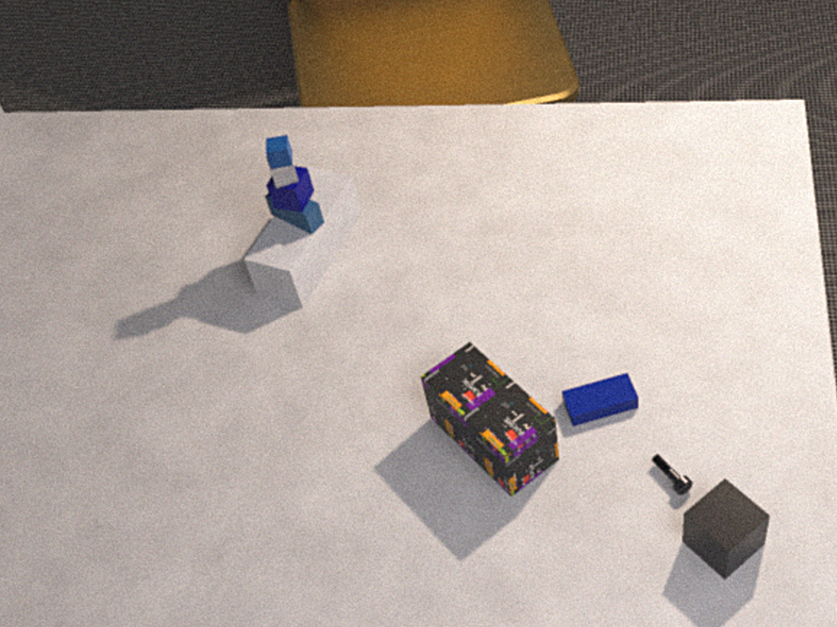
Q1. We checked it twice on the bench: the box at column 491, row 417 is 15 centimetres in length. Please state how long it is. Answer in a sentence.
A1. Along its longest axis, the box at column 491, row 417 measures 15 centimetres.

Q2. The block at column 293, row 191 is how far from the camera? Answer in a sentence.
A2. The depth of the block at column 293, row 191 is 126.2 centimetres.

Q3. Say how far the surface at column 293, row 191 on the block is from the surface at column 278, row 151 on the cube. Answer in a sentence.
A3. A string stretched from the surface at column 293, row 191 on the block to the surface at column 278, row 151 on the cube would measure 5.3 centimetres.

